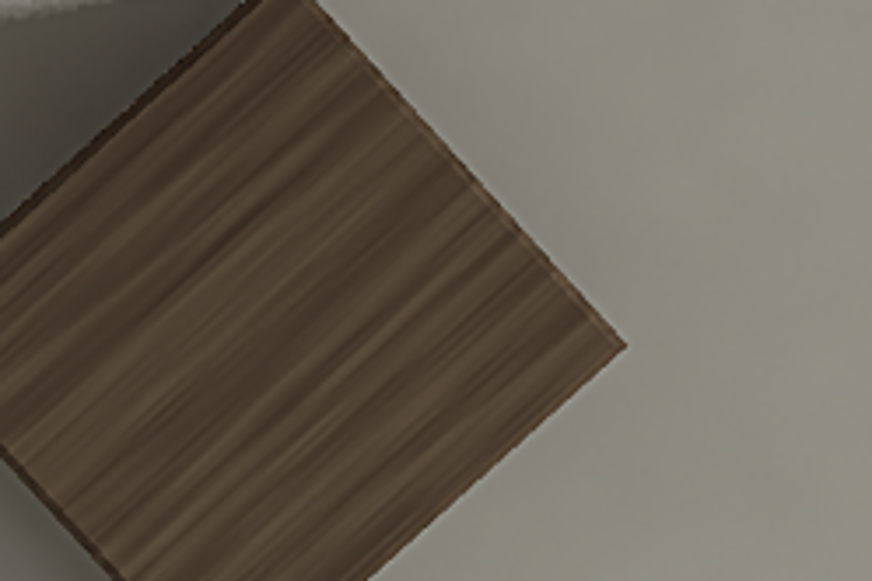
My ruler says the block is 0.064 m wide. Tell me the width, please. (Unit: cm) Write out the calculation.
True size ≈ 6.4 cm (as stated)
No estimate is needed, so the answer is 6.4 cm.
